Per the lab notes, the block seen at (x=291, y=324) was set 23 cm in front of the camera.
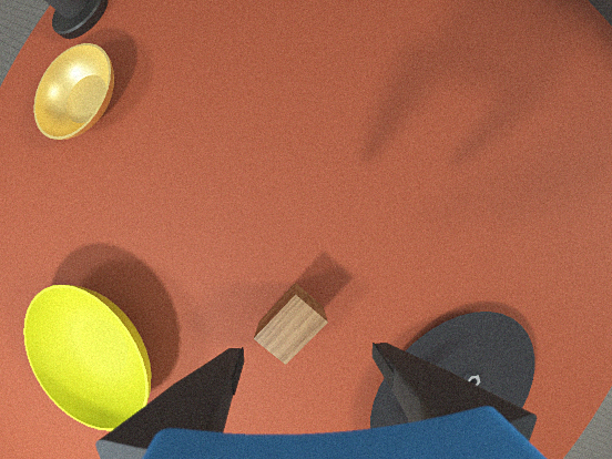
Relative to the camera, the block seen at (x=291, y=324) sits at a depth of 23 cm.
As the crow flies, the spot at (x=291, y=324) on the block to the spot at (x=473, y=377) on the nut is 20 cm.
